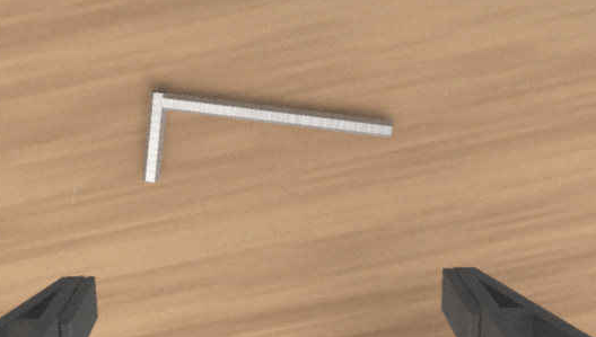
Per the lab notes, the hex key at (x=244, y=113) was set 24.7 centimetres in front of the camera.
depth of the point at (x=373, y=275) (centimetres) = 26.6
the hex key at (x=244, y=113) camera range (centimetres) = 24.7
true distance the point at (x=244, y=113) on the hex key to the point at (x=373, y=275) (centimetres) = 6.4
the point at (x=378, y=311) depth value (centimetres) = 27
